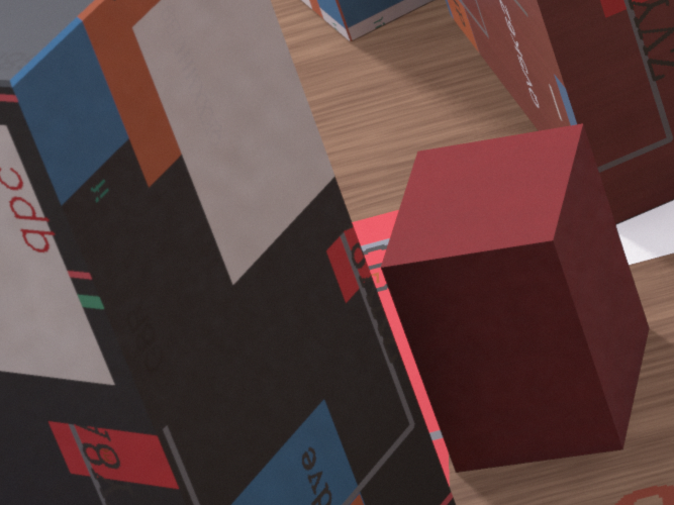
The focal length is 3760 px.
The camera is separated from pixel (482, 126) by 858 millimeters.
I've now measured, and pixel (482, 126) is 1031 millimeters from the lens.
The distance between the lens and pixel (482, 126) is 1031 millimeters.
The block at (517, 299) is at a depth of 863 millimeters.
